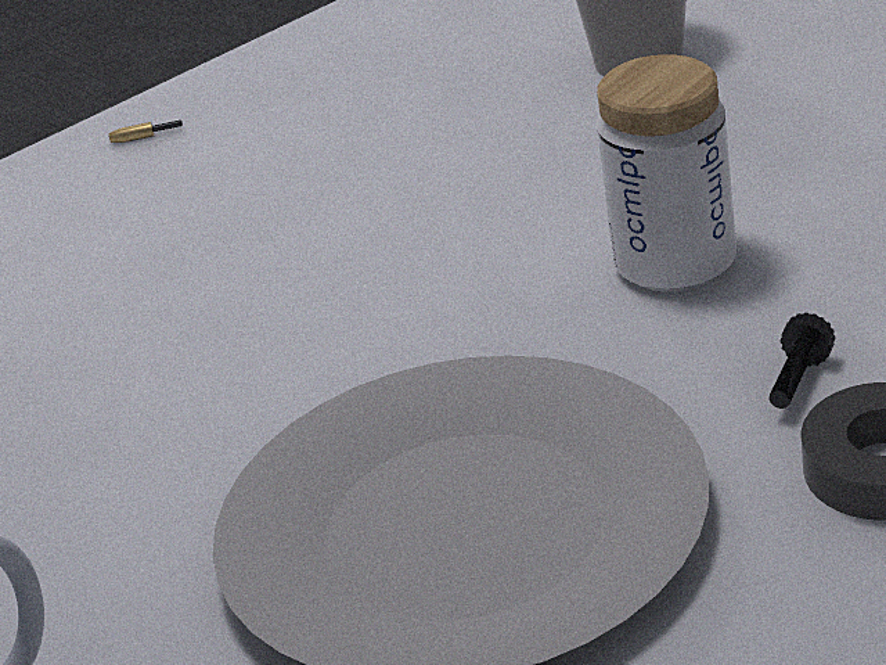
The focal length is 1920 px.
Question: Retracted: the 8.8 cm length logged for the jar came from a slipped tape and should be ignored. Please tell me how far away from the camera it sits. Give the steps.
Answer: Physical size ~ 11.5 cm
Edge pixels: (653, 55), (679, 289)
Size in pixels = sqrt((679 - 653)**2 + (289 - 55)**2) = 235 px
Depth = focal length * physical size / size in pixels = 1920 * 11.5 / 235 = 94.0 cm
